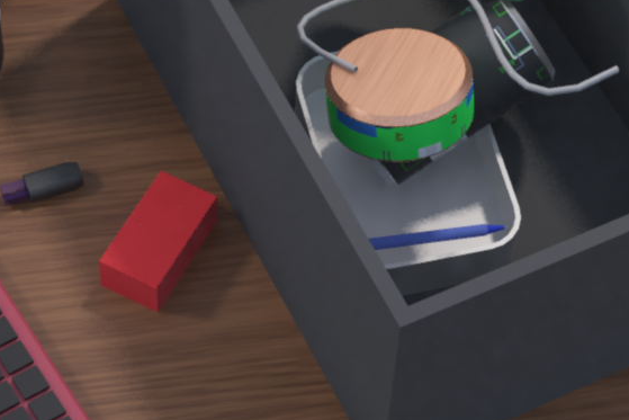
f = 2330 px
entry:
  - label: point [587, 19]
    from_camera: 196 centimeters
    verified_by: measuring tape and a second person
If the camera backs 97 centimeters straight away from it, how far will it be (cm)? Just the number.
293
